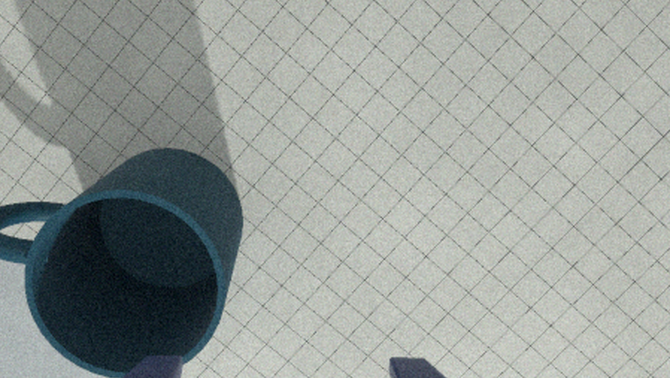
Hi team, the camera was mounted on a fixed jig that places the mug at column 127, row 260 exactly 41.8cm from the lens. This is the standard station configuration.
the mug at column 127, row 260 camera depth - 41.8cm
